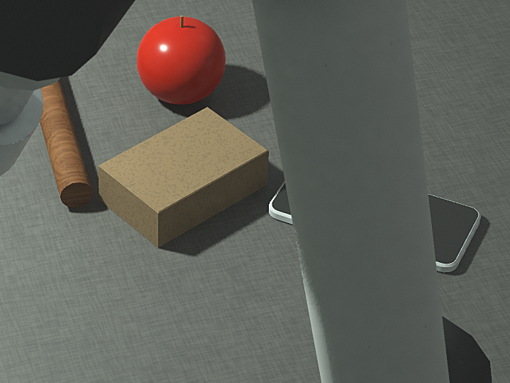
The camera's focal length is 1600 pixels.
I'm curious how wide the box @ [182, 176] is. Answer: Maybe 0.08 m.
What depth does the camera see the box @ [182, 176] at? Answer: Roughly 1.18 m from the viewpoint.
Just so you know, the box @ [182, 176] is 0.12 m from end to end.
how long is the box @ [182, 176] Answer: The answer is 0.12 m.
